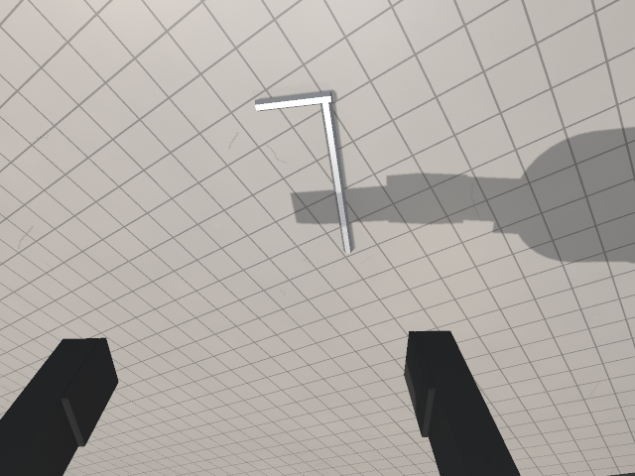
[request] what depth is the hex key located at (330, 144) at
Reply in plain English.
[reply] Its depth is about 182 mm.
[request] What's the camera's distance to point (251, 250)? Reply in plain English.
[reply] It's about 233 mm away.
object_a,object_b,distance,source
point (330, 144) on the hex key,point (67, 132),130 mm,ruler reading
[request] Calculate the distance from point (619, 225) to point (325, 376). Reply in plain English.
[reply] I get 214 mm.
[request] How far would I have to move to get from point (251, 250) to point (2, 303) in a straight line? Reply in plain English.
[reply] Straight line: 203 mm.
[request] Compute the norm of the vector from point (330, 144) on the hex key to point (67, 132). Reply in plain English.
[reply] Straight line: 130 mm.
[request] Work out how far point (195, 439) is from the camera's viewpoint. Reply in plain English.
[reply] The depth is 421 mm.
